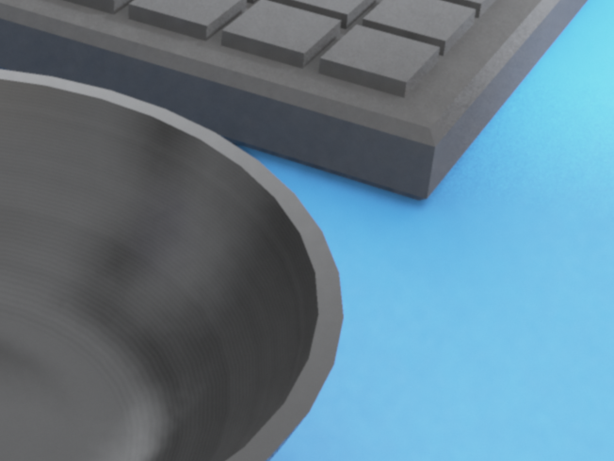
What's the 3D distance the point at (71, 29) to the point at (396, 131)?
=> 6.4 cm
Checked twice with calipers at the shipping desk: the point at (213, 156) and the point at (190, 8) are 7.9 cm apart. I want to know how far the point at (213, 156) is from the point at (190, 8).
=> 7.9 cm
